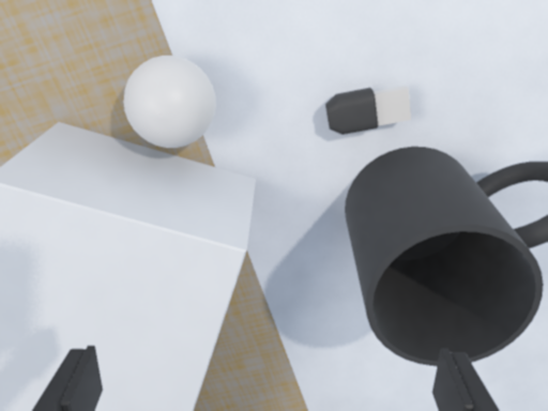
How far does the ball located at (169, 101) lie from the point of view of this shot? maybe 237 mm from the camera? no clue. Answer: Maybe 226 mm.
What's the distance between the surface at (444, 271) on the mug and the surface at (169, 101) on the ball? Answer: Close to 172 mm.
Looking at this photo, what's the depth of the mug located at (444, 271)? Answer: It's 285 mm away.
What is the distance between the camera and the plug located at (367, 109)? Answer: I'd say 254 mm.
